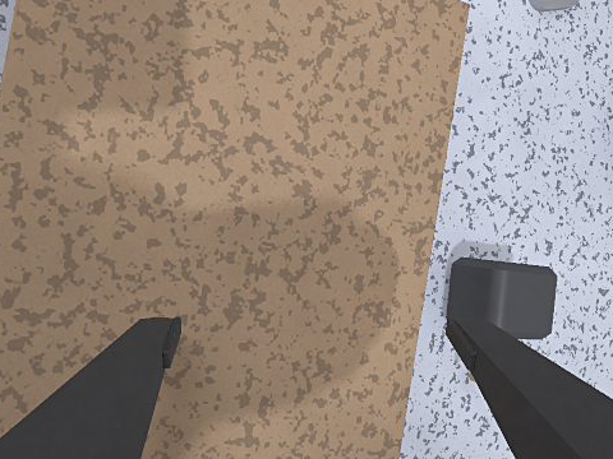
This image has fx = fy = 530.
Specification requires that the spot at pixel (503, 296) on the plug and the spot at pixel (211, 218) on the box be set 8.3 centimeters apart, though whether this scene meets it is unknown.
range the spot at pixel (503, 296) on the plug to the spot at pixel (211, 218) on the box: 10 centimeters.
